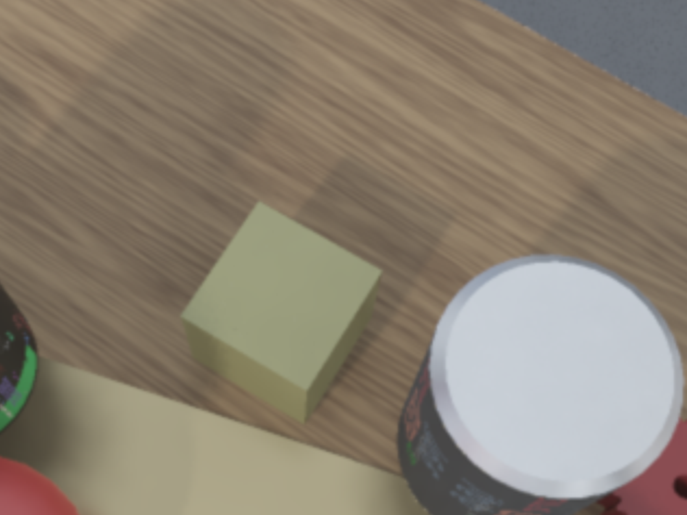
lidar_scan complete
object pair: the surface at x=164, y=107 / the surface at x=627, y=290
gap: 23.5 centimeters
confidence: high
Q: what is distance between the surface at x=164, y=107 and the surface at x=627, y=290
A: 23.5 centimeters
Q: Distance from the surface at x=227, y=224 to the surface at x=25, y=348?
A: 10.4 centimeters
